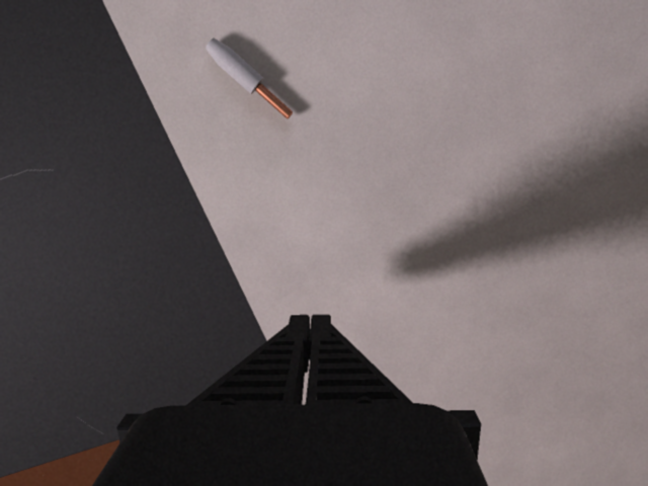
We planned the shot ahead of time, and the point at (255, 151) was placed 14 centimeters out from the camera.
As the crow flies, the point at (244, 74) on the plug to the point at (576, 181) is 12.4 centimeters.
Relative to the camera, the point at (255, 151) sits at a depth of 14 centimeters.
